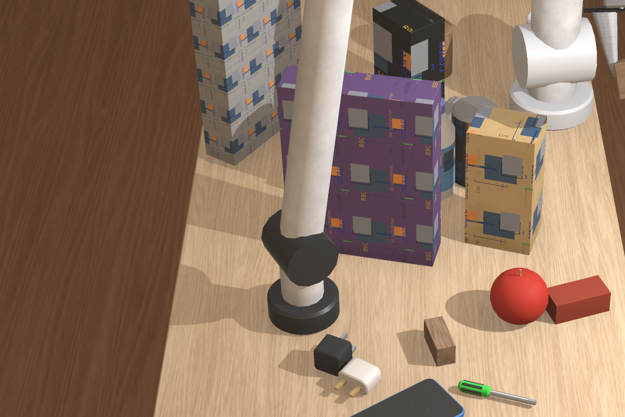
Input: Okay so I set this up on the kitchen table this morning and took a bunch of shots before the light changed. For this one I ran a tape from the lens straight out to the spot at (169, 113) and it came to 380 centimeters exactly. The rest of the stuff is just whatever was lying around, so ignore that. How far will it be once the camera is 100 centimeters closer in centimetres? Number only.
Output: 280
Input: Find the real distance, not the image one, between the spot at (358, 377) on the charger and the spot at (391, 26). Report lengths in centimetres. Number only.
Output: 64
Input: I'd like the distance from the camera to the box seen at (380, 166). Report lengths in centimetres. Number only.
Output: 200
